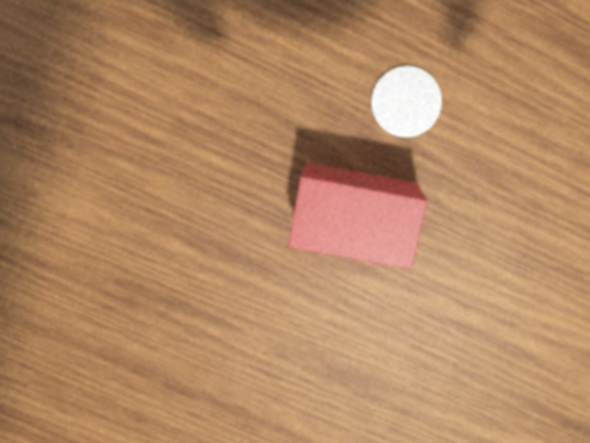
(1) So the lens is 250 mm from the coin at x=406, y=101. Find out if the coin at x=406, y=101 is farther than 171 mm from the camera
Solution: yep
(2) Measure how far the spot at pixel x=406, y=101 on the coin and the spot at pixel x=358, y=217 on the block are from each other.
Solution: 54 mm
